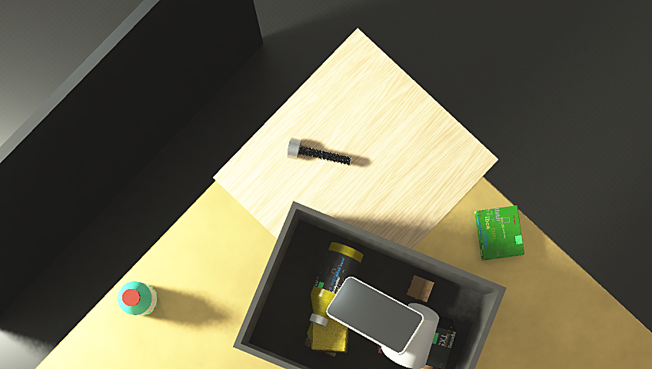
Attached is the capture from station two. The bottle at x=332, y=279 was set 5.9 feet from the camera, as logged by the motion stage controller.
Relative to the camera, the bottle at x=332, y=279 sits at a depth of 5.9 feet.
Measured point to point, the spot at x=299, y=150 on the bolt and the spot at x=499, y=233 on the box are 1 foot apart.
